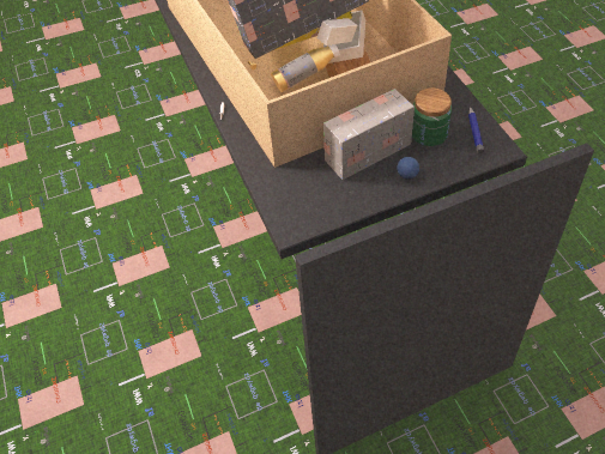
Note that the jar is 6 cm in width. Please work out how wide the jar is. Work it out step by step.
Real span ≈ 6.0 cm (from the question)
No estimate is needed, so the answer is 6.0 cm.
